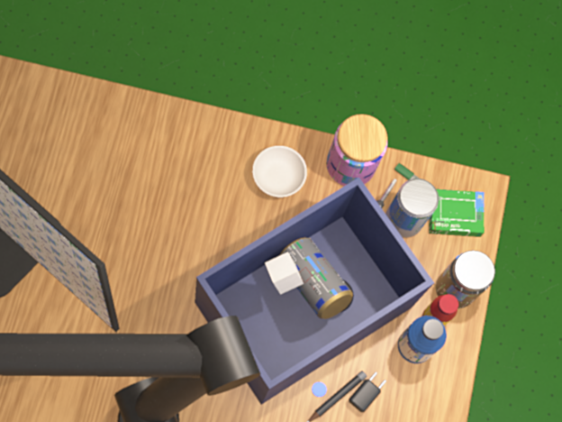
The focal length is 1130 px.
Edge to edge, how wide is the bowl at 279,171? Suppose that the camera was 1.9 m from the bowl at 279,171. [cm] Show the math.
Distance from the camera = 190.0 cm (from the question)
Opposite edges: (253, 171), (306, 171)
Size in pixels = 306 - 253 = 53 px
Real size = distance from the camera * size in pixels / focal length = 190.0 * 53 / 1130 = 8.9 cm
